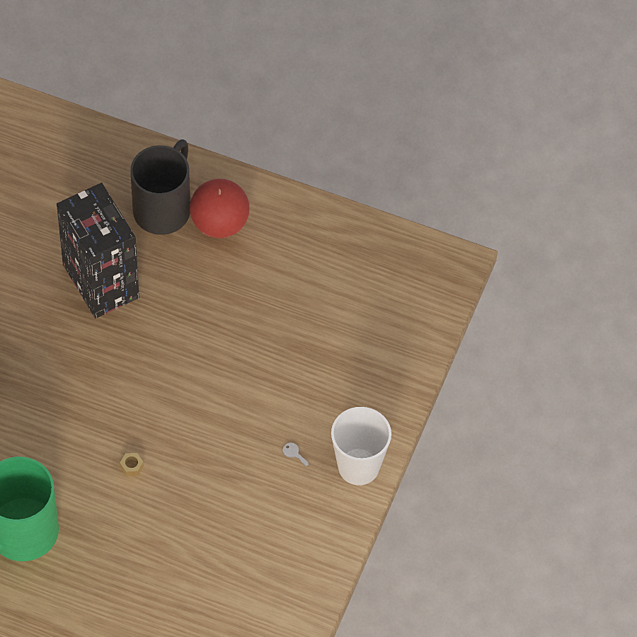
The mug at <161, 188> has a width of 0.07 metres.
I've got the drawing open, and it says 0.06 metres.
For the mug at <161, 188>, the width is 0.06 metres.
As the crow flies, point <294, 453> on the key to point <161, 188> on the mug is 0.35 metres.
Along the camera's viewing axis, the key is 3.09 metres out.
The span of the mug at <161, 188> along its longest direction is 0.1 metres.
